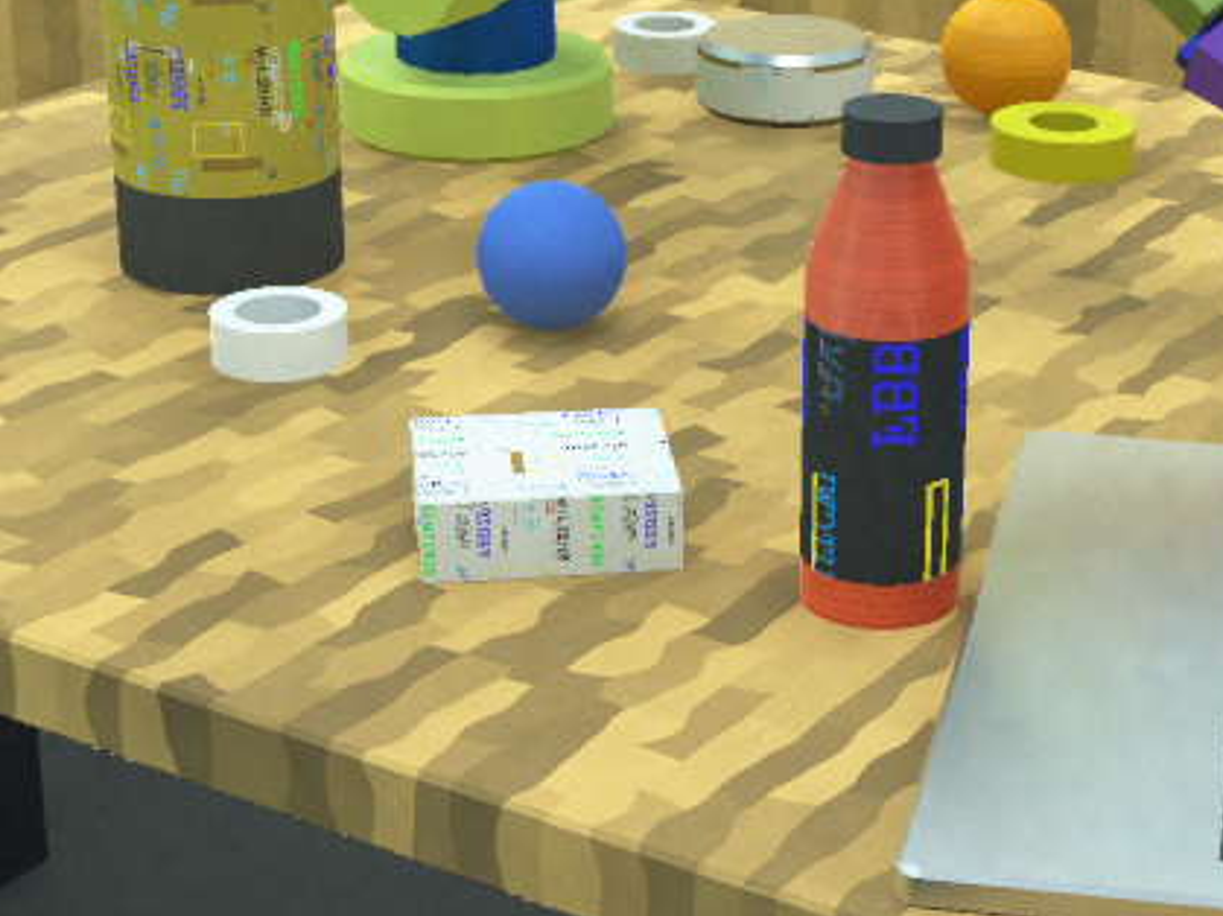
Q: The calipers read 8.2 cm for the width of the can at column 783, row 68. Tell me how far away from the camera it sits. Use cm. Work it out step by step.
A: Physical size = 8.2 cm, as given
Edge pixels: (699, 71), (874, 71)
Size in pixels = 874 − 699 = 175 px
Focal length ≈ 2990 px
Depth = focal length × physical size / size in pixels = 2990 × 8.2 / 175 = 140.1 cm
